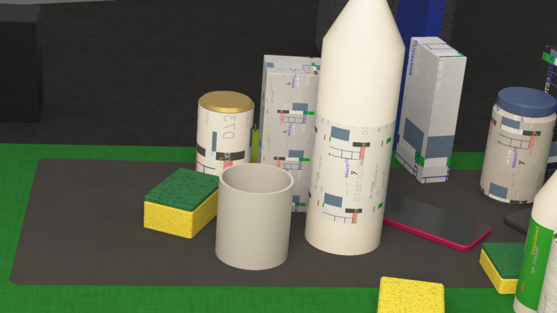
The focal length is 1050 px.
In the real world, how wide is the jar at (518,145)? About 77 mm.
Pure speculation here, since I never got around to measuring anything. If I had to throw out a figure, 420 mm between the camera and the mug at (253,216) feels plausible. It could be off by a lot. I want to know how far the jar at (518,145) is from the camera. About 1298 mm.
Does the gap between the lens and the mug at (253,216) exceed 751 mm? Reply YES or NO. YES.
